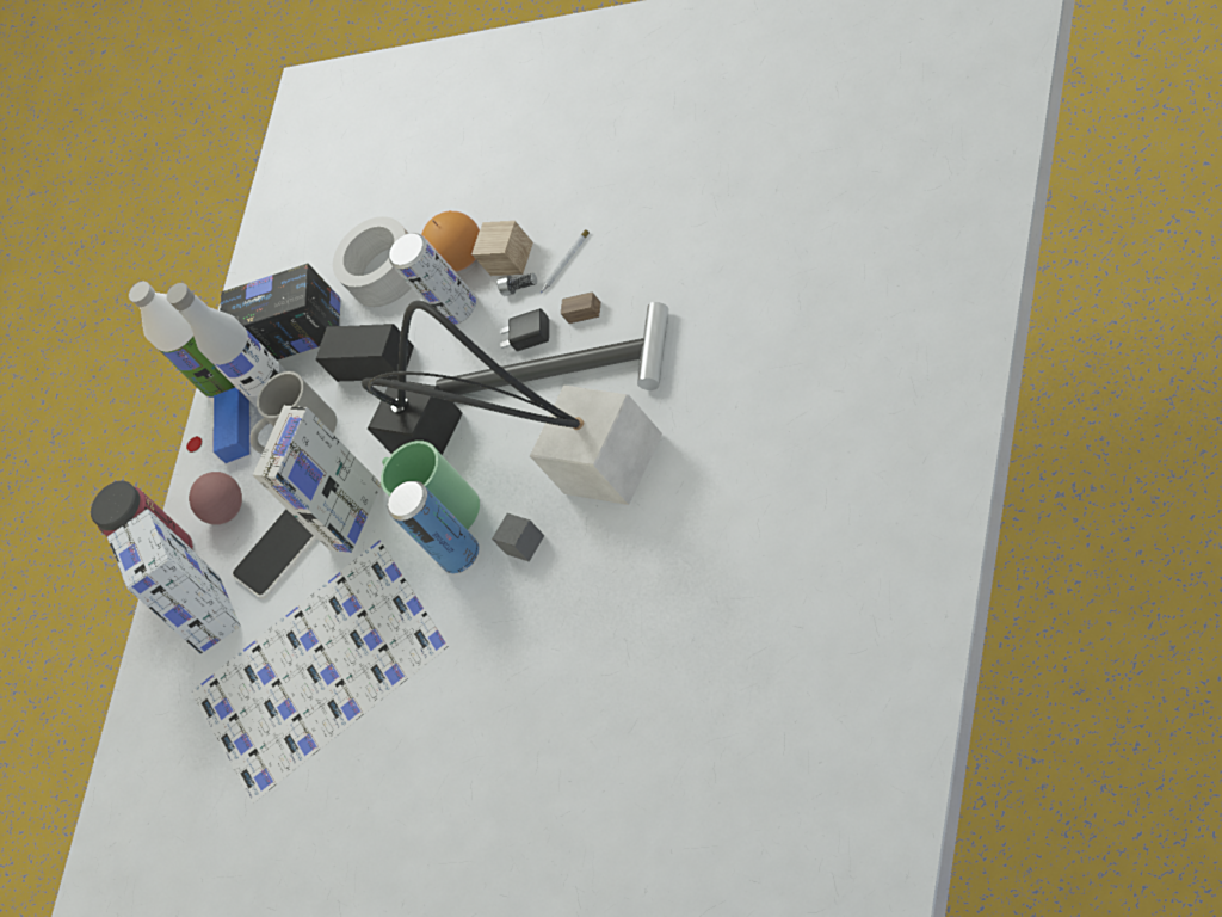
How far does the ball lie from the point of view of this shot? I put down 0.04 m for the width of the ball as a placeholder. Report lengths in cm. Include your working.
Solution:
True size ≈ 6.5 cm
Edge pixels: (189, 498), (241, 498)
Apparent size = 241 − 189 = 52 px
Focal length ≈ 3710 px
Distance = focal length × true size / apparent size = 3710 × 6.5 / 52 = 463.8 cm
